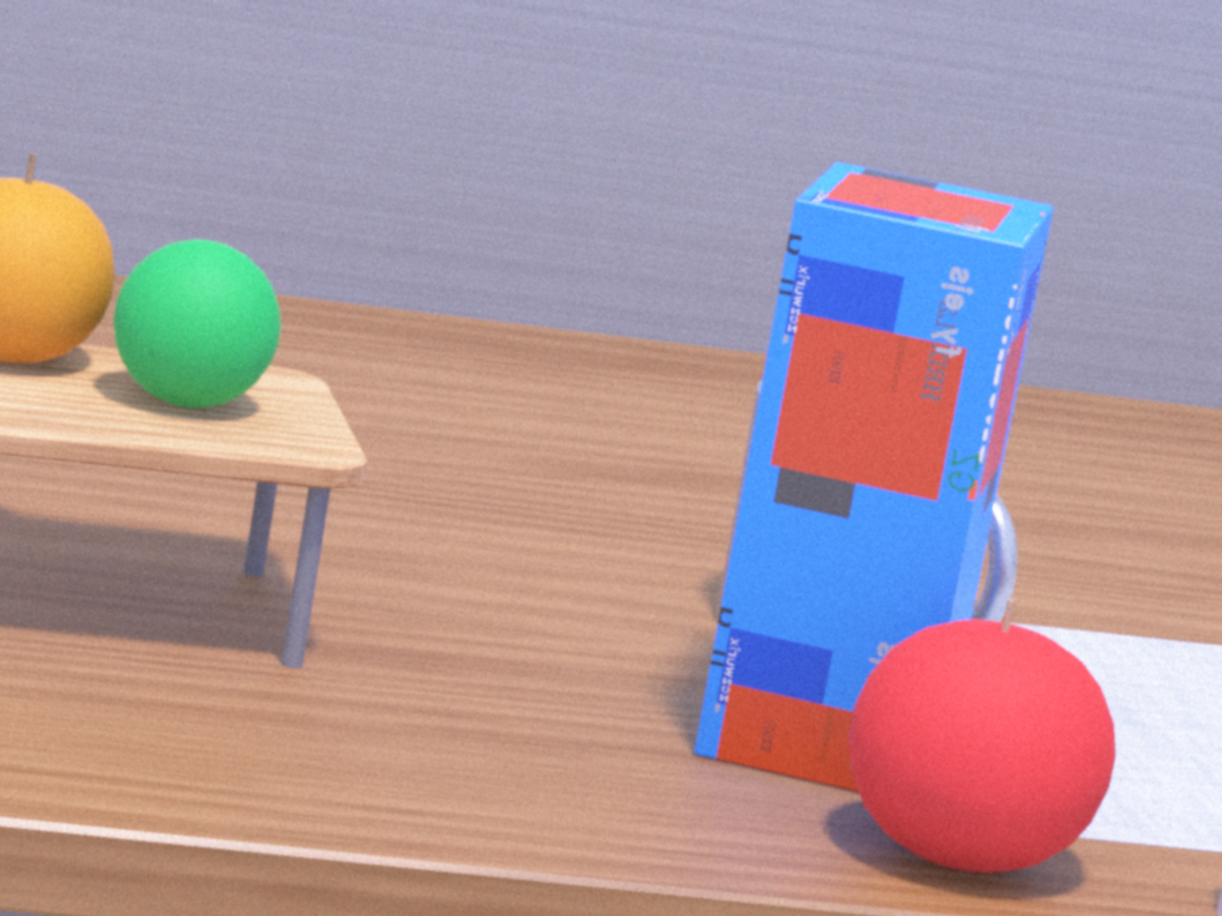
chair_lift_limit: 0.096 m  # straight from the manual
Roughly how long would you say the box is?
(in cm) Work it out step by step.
Distance from the camera ~ 153.7 cm
Edges: (809, 780), (928, 181)
Span in pixels = sqrt((928 - 809)**2 + (780 - 181)**2) = 611 px
Focal length ~ 4670 px
Physical span = distance from the camera * span in pixels / focal length = 153.7 * 611 / 4670 = 20.1 cm
